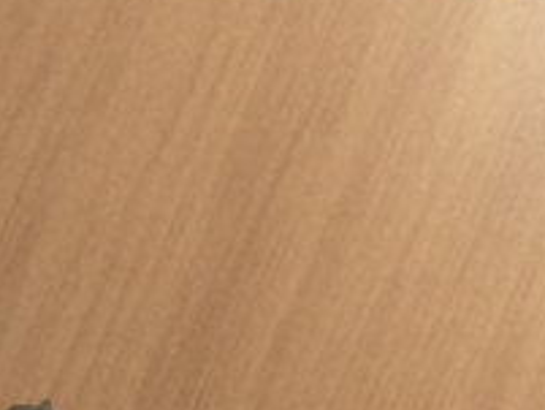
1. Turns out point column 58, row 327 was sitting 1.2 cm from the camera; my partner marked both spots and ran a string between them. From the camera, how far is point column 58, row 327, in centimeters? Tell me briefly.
About 40.7 cm, going by the photo. Is 1.2 cm a typo?
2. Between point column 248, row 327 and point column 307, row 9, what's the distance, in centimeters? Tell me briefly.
They're about 13.3 cm apart.
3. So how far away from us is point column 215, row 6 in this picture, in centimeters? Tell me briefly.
I'd estimate 39.2 cm.
